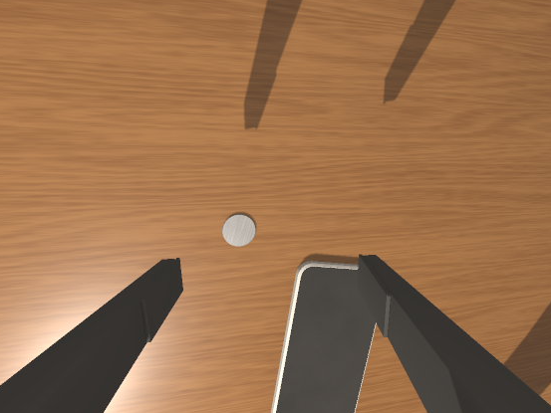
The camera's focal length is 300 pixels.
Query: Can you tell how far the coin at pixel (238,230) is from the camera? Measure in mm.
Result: 218 mm.
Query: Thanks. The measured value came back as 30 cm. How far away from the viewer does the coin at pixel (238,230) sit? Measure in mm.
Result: 300 mm.
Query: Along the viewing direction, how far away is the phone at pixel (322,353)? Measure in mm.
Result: 338 mm.
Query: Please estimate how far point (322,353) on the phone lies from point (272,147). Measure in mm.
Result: 234 mm.
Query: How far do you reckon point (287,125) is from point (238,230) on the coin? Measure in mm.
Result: 112 mm.
